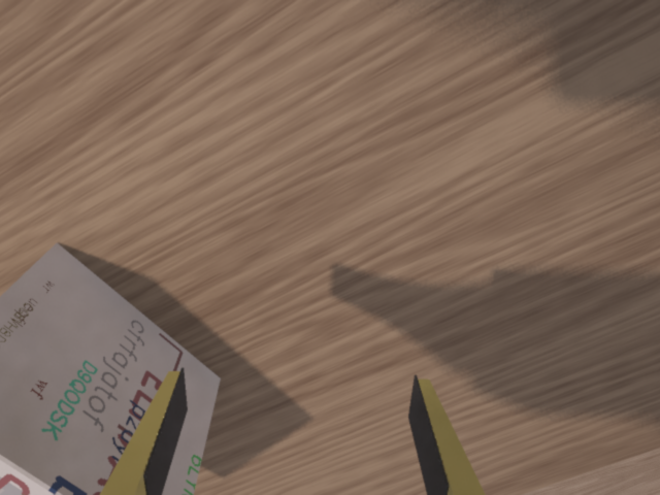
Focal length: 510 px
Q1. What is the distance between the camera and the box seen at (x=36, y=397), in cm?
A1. 16.3 centimetres

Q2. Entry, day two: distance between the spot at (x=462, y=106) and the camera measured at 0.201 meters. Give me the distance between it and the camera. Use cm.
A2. 20.1 centimetres

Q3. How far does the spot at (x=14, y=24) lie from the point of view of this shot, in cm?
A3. 18 centimetres

